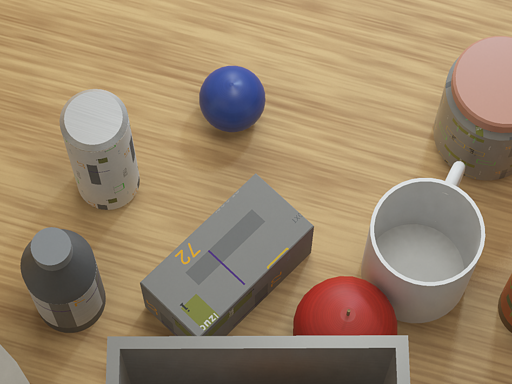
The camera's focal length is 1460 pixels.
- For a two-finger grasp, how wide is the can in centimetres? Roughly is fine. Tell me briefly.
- The physical width of the can comes out to 5 cm.
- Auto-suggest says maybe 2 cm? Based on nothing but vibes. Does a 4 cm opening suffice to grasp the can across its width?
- No
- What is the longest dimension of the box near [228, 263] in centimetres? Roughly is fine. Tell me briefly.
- The true length of the box near [228, 263], not its pixel size, is 14 cm.
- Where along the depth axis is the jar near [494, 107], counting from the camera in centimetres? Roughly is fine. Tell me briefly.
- The distance between the lens and the jar near [494, 107] is 116 cm.
